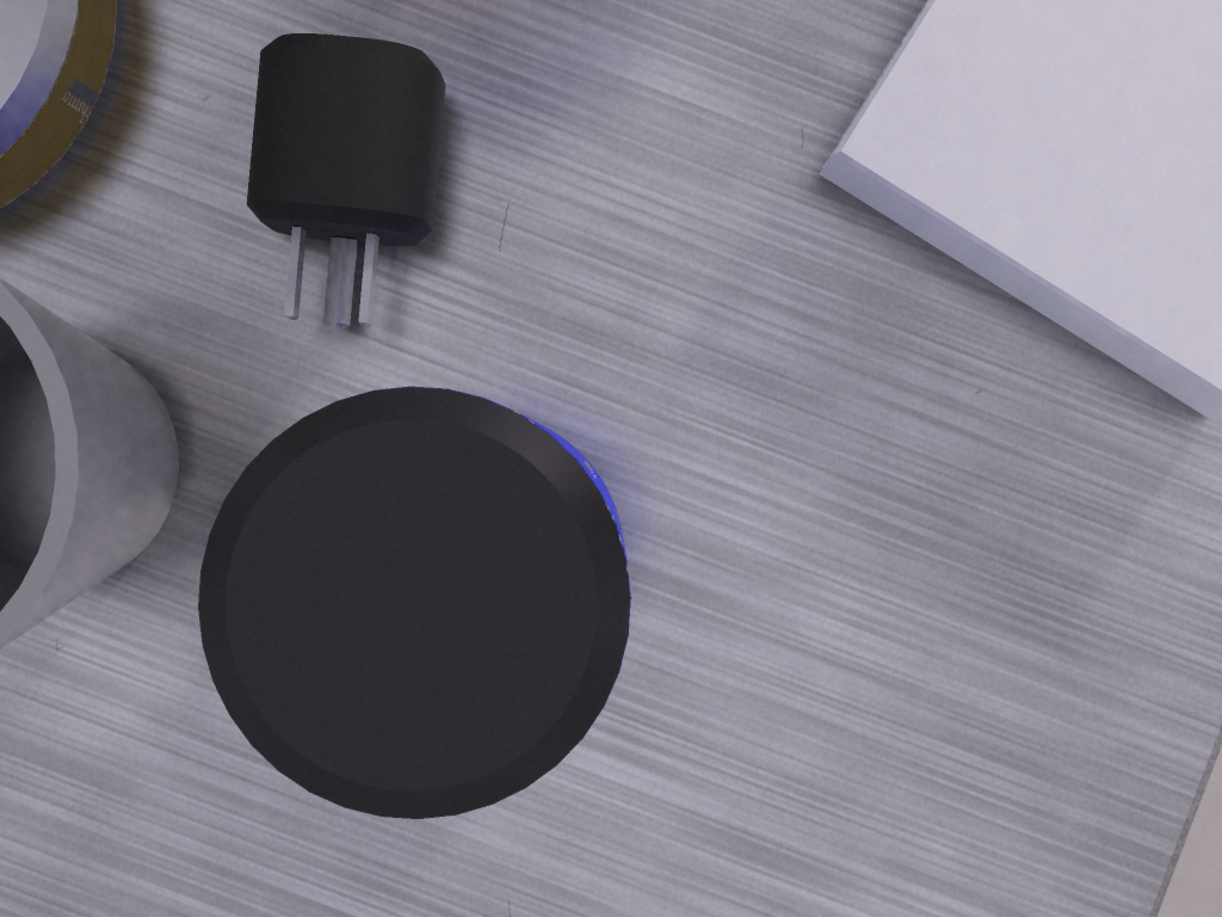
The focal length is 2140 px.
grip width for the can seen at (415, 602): 0.053 m
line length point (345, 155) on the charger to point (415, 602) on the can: 0.119 m
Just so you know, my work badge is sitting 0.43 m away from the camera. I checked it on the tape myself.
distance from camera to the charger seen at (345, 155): 0.354 m
